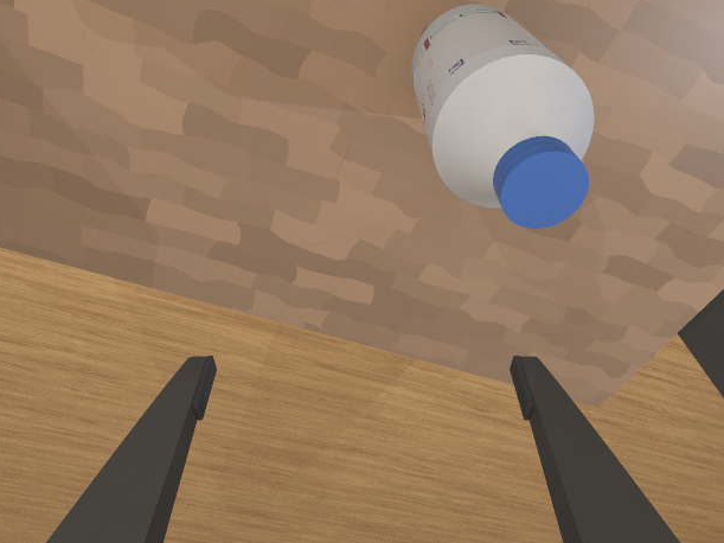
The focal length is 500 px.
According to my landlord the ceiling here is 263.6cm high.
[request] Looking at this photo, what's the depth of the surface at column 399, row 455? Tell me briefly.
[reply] 162.3cm from the camera.
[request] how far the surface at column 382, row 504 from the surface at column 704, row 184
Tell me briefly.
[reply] 173.3cm
